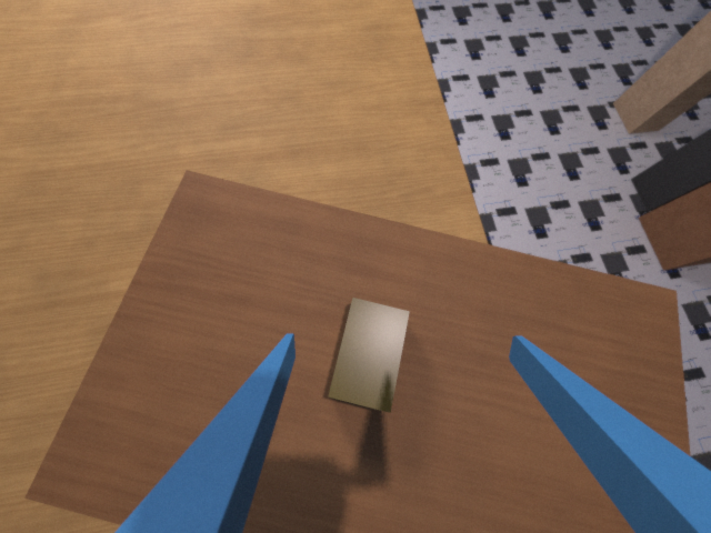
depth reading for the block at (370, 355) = 29.1 cm.
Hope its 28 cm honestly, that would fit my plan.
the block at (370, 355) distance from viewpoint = 29.1 cm.
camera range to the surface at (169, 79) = 41.8 cm.
